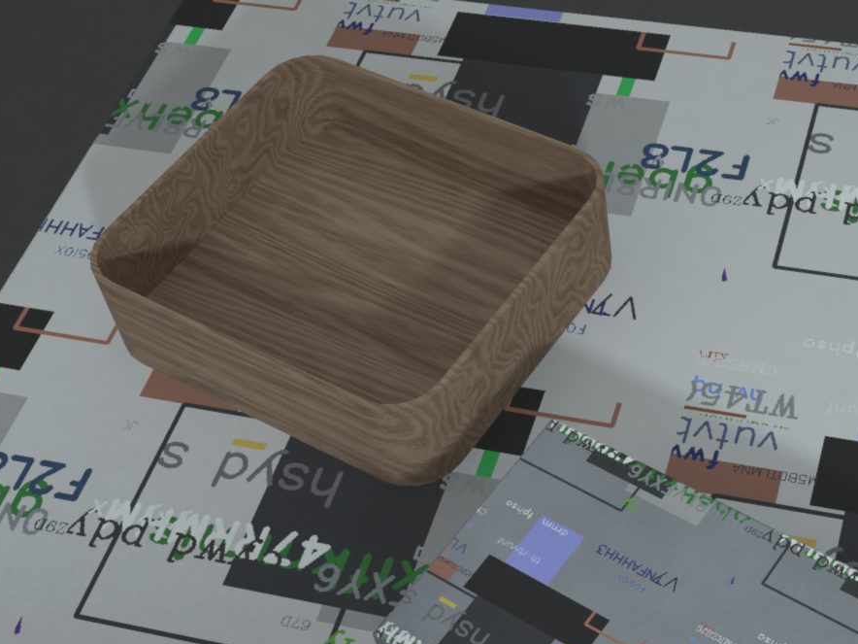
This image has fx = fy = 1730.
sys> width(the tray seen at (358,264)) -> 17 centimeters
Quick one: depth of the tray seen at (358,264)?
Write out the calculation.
Real span = 17.0 cm (as stated)
Opposite edges: (172, 164), (550, 348)
Apparent span = sqrt((550 - 172)**2 + (348 - 164)**2) = 420 px
Distance from the camera = focal length * real span / apparent span = 1730 * 17.0 / 420 = 70.0 cm
